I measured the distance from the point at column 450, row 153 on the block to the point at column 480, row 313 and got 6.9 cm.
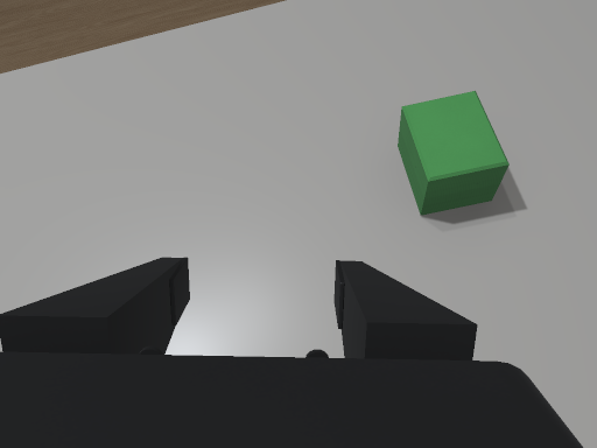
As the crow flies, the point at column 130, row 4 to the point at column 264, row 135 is 133.1 cm.
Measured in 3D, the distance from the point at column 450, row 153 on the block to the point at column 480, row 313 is 6.9 cm.
